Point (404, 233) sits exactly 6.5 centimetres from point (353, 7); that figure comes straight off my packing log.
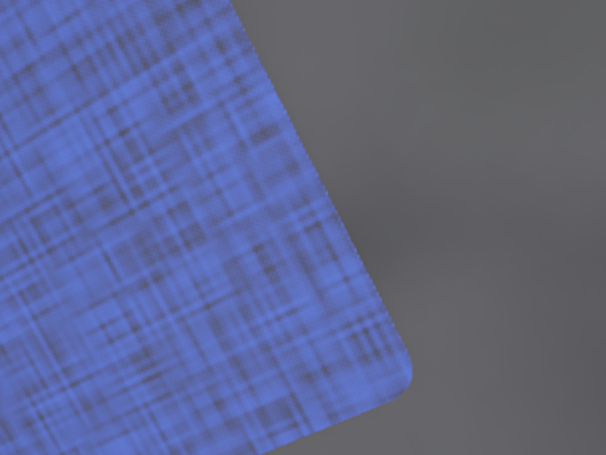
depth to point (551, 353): 19.1 centimetres
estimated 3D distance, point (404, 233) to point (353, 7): 6.5 centimetres
